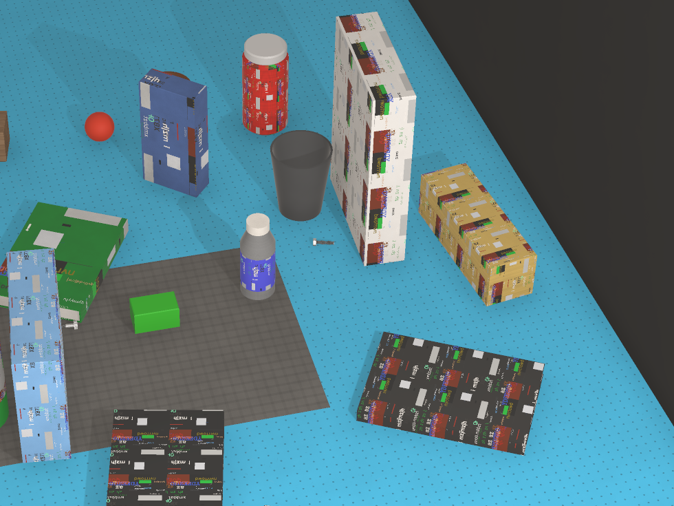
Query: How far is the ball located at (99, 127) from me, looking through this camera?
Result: Roughly 2.66 m.
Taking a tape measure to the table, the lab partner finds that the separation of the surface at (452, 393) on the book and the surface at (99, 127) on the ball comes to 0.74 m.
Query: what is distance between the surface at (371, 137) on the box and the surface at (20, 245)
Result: Roughly 0.54 m.
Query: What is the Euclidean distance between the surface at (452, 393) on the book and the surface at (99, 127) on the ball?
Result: 0.74 m.
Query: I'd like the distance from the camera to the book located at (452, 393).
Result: Roughly 2.47 m.
